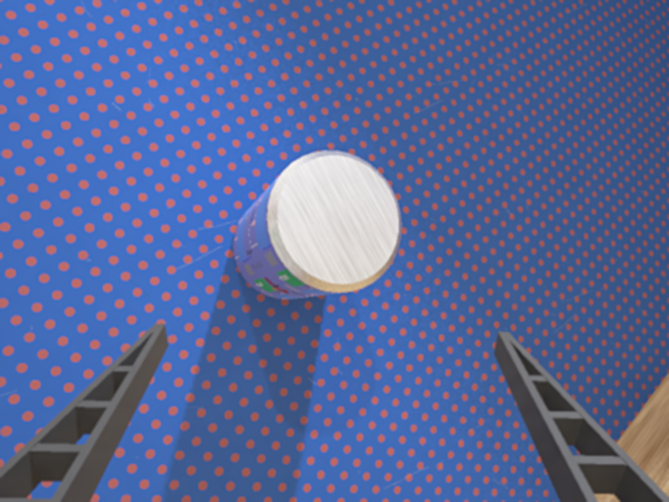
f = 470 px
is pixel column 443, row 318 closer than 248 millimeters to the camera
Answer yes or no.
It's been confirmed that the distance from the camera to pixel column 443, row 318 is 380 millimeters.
no

